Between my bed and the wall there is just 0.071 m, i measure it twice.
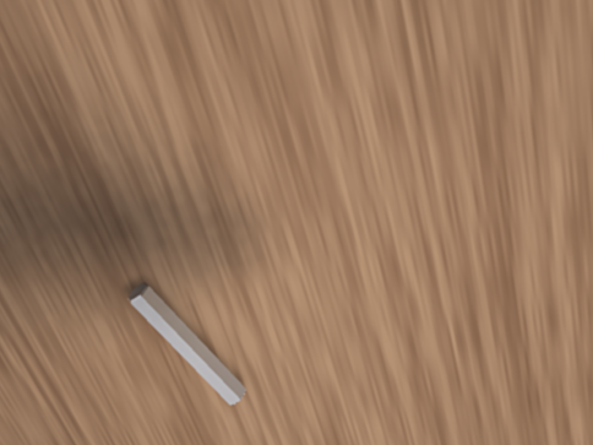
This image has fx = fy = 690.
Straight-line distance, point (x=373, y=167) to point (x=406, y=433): 0.115 m.
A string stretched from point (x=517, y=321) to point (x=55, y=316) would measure 0.161 m.
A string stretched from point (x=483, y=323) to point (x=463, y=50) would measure 0.098 m.
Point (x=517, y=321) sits 0.247 m from the camera.
